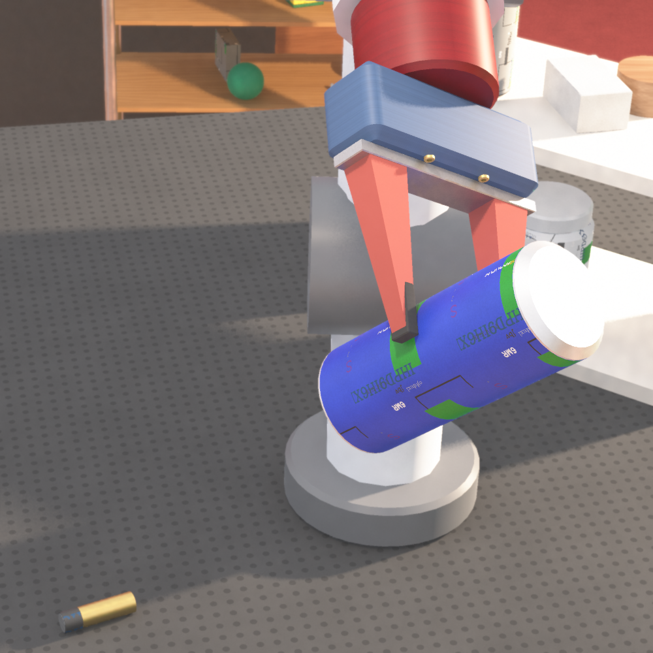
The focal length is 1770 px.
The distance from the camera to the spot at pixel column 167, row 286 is 1.543 m.
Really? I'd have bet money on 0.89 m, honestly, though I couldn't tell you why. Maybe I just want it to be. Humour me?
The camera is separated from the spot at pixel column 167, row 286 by 1.543 m.
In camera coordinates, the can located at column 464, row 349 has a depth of 0.737 m.
